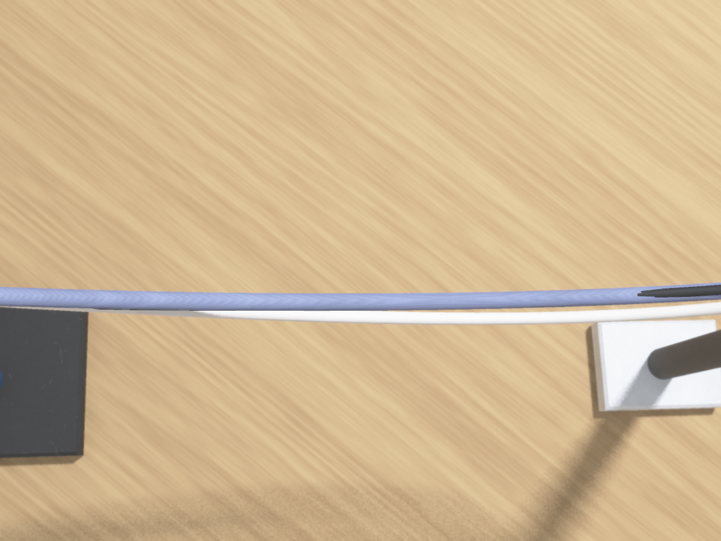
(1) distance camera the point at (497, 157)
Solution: 58.8 cm
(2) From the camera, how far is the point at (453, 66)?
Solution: 59.9 cm
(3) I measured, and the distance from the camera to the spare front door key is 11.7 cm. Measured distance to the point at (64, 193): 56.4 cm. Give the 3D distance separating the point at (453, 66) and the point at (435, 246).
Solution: 13.1 cm
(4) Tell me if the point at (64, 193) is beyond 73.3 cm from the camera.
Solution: No
